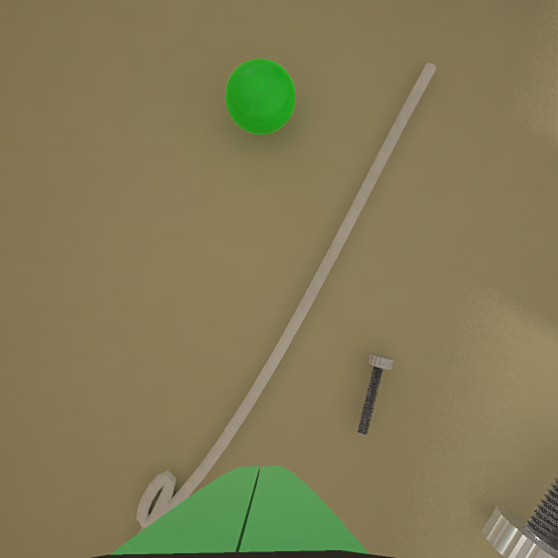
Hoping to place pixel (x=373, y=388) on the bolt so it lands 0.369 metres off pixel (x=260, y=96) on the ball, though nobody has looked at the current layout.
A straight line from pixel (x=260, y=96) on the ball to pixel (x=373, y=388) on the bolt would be 0.163 metres long.
